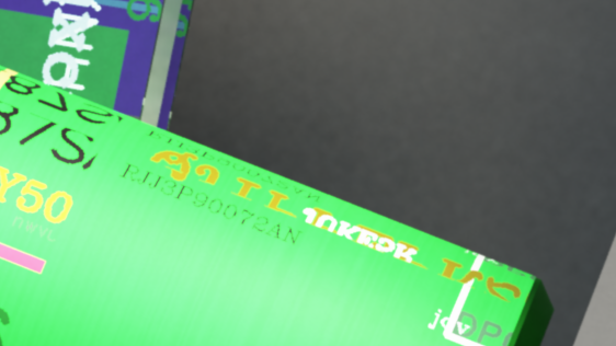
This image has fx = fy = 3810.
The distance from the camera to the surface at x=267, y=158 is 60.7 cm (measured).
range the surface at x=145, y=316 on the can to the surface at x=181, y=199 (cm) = 1.8
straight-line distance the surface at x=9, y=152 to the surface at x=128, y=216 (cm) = 1.8
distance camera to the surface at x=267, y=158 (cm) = 60.7
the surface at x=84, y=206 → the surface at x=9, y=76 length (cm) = 2.7
